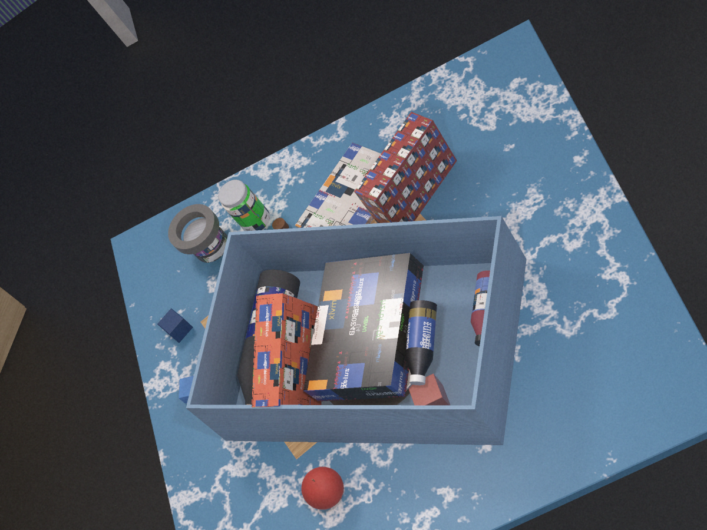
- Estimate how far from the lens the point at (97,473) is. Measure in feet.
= 13.1
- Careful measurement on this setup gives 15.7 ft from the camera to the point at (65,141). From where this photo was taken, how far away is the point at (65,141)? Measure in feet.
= 15.7
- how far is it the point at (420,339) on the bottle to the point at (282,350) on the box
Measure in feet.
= 0.9
